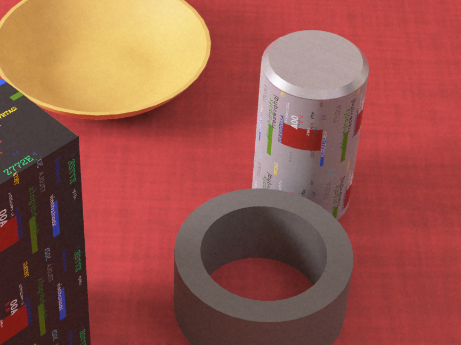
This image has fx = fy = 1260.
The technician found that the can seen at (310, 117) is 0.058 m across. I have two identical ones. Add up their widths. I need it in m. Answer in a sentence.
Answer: It works out to 0.116 m.
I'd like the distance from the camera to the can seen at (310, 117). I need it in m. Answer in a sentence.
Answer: The z-distance from the camera to the can seen at (310, 117) is 0.682 m.
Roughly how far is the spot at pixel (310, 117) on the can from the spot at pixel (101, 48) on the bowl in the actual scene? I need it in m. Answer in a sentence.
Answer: Measured point to point, the spot at pixel (310, 117) on the can and the spot at pixel (101, 48) on the bowl are 0.228 m apart.
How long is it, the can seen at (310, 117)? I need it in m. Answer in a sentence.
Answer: The span of the can seen at (310, 117) along its longest direction is 0.094 m.
